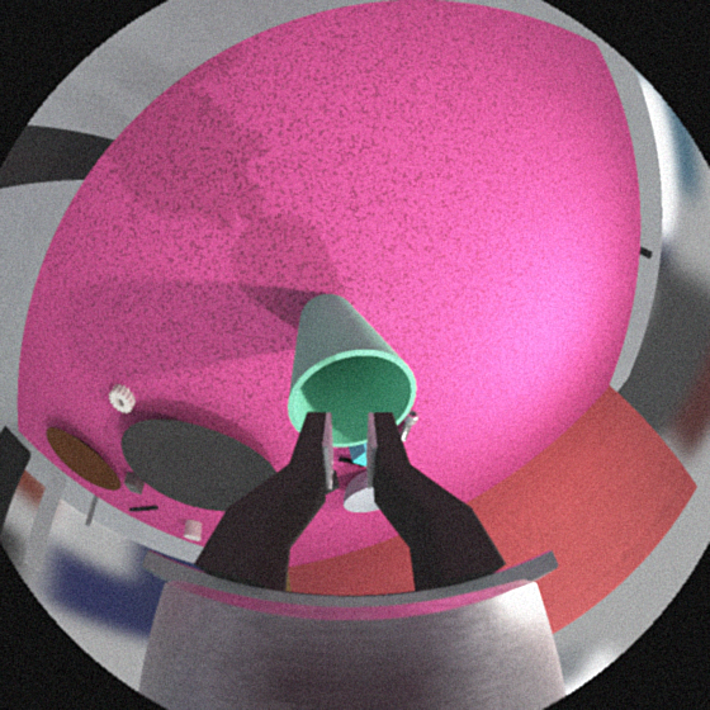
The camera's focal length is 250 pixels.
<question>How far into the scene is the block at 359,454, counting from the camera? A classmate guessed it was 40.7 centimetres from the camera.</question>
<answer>Approximately 30.2 centimetres.</answer>
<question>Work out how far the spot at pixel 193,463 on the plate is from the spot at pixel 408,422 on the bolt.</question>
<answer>Approximately 30.4 centimetres.</answer>
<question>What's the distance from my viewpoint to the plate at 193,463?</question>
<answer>Approximately 27.8 centimetres.</answer>
